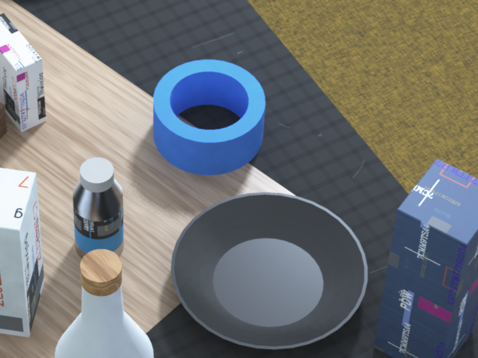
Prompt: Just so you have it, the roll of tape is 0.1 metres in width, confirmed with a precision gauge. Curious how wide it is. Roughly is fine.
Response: 0.1 metres

